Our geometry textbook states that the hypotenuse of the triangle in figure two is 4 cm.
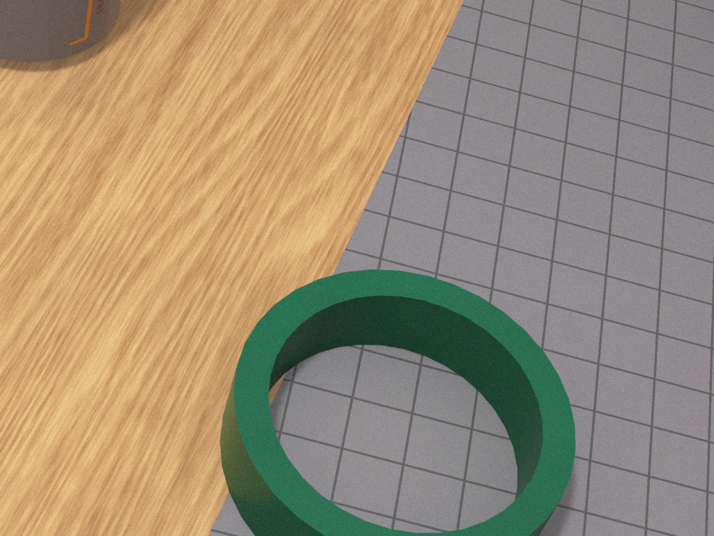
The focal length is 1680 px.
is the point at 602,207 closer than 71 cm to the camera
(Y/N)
Y.
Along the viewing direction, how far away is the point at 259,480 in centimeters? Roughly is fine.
43 cm.
